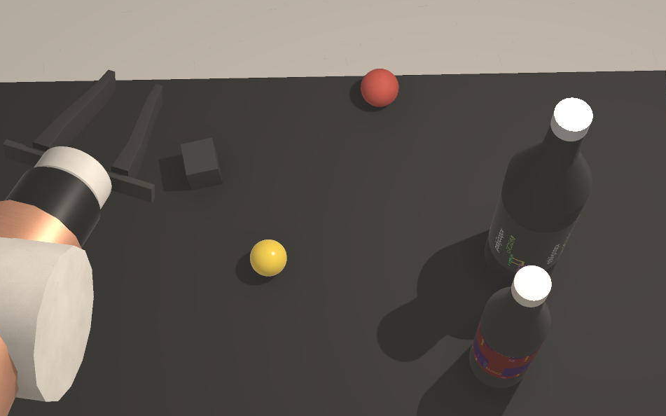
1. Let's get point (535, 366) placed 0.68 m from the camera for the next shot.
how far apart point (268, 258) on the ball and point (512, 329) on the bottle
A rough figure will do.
0.28 m.
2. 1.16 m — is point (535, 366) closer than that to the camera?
Yes.
